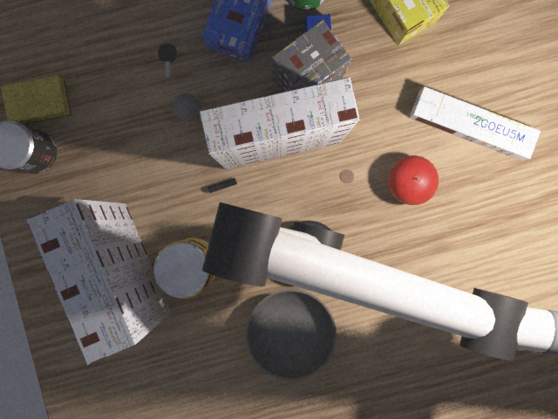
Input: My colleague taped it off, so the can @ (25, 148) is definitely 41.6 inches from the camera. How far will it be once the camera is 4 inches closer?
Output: 37.6 inches.
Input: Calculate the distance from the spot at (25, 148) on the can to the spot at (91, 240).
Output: About 9.8 inches.
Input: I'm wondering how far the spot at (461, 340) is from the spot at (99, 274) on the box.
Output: About 18.2 inches.
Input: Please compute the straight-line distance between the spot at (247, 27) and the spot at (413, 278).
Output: About 17.2 inches.
